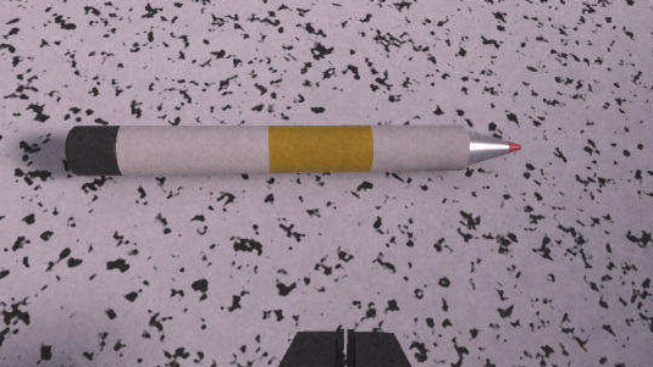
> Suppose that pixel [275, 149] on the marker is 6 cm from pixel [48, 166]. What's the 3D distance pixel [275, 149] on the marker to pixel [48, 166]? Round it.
6 cm
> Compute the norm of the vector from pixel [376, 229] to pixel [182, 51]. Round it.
about 8 cm
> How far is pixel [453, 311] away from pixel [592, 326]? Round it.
about 4 cm
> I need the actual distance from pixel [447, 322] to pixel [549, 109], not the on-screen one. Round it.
about 8 cm
